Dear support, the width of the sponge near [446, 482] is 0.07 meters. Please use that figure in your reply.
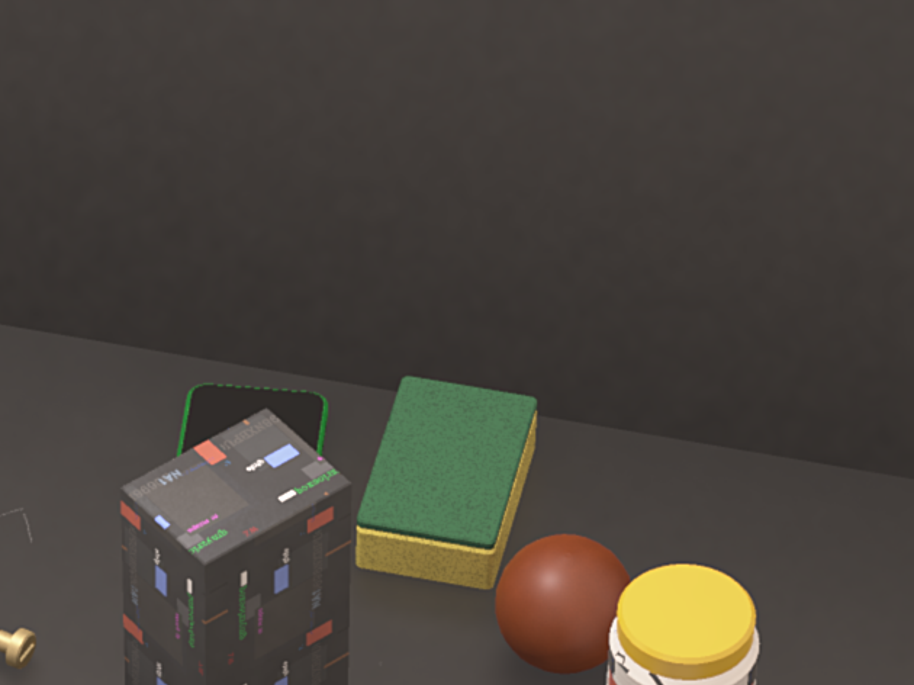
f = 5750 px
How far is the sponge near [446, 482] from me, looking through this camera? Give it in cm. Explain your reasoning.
Actual size = 7.0 cm (your figure)
Endpoints: (376, 461), (517, 503)
Size in the image = sqrt((517 - 376)^2 + (503 - 461)^2) = 147 px
Distance from the camera = focal length * actual size / size in the image = 5750 * 7.0 / 147 = 273.8 cm
